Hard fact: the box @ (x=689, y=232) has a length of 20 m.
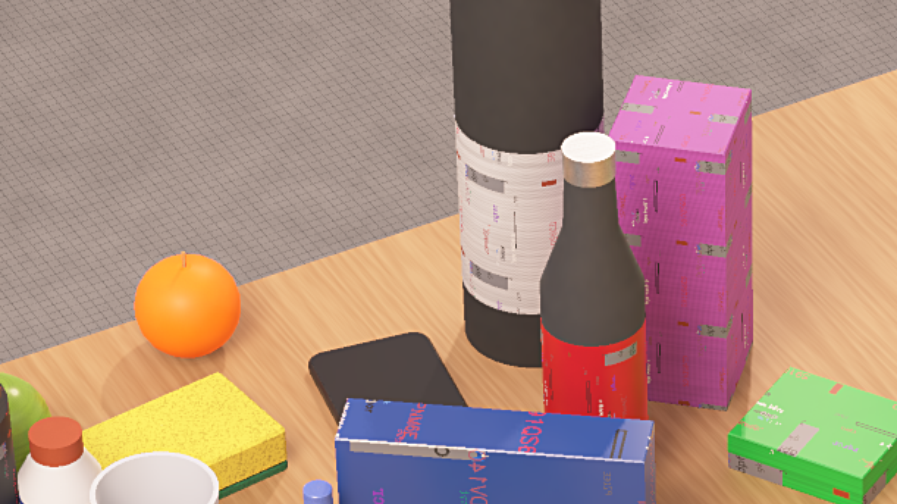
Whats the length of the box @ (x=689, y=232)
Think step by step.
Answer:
20 m can't be right, so I'll go by the picture.
Distance from the camera ≈ 303.6 cm
Endpoints: (679, 81), (683, 404)
Size in the image = √((683 - 679)² + (404 - 81)²) = 323 px
Focal length ≈ 5170 px
Actual size = distance from the camera × size in the image / focal length = 303.6 × 323 / 5170 = 19.0 cm
